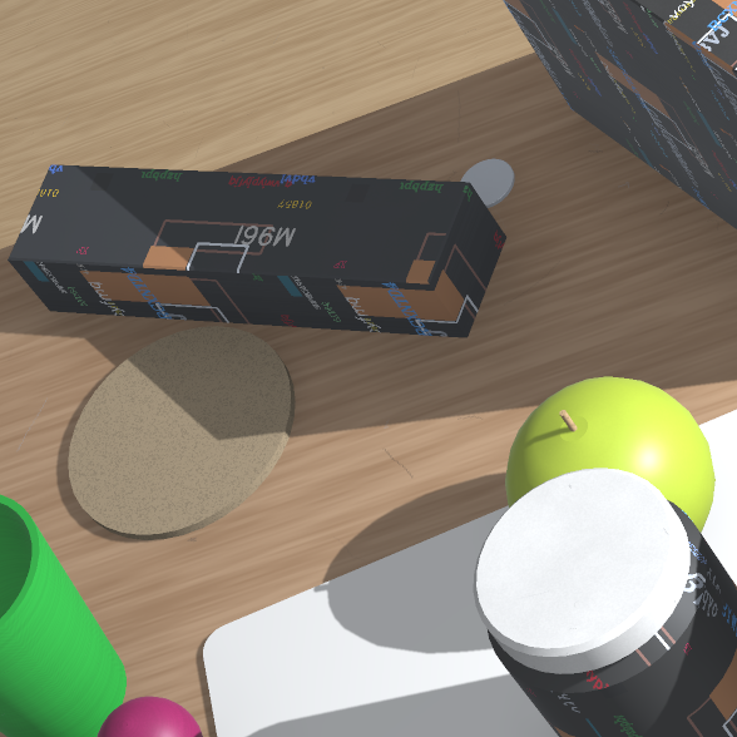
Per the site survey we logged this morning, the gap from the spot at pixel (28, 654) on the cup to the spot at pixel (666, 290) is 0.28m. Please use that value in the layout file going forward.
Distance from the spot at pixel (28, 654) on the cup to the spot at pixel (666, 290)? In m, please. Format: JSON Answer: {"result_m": 0.28}
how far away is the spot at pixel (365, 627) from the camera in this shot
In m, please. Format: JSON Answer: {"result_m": 1.58}
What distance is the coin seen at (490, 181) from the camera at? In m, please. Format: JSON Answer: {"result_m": 1.68}
